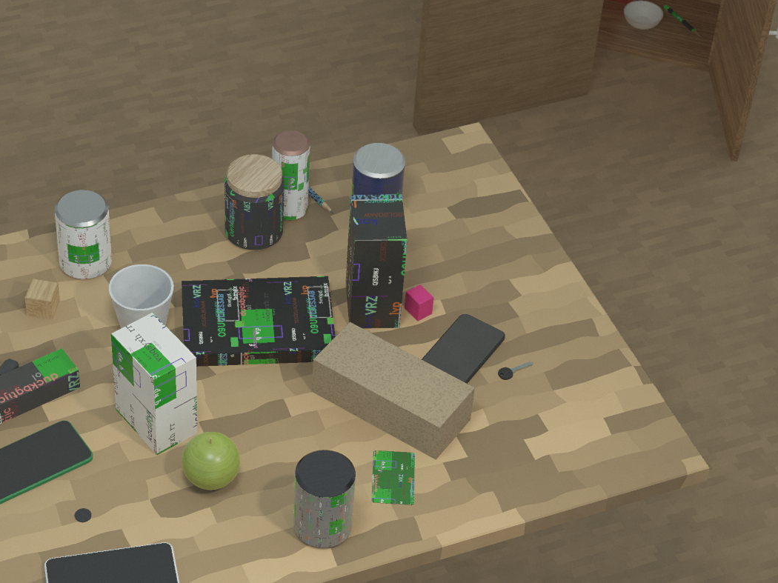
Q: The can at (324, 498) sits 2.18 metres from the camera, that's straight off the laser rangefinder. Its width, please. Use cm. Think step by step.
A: Depth = 218.0 cm (given)
Endpoints: (294, 497), (353, 500)
Size in pixels = √((353 − 294)² + (500 − 497)²) = 59 px
Focal length ≈ 1970 px
Real size = depth × size in pixels / focal length = 218.0 × 59 / 1970 = 6.5 cm
